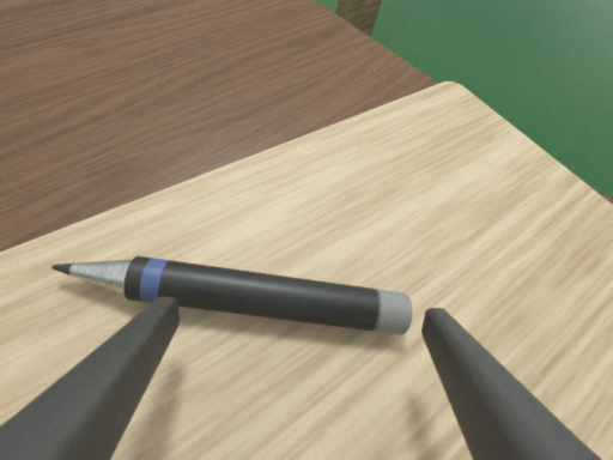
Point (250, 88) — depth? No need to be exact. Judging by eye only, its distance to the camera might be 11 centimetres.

22 centimetres

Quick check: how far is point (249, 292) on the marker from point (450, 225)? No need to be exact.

11 centimetres

